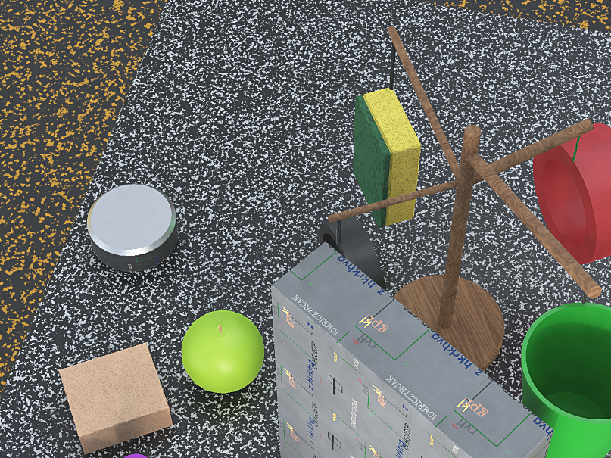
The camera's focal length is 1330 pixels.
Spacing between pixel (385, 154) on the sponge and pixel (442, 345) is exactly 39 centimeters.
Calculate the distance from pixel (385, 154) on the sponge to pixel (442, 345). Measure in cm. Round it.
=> 39 centimeters, as you mentioned.
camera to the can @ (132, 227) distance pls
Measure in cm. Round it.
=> 164 centimeters from the camera.
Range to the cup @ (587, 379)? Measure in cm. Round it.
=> Depth: 122 centimeters.
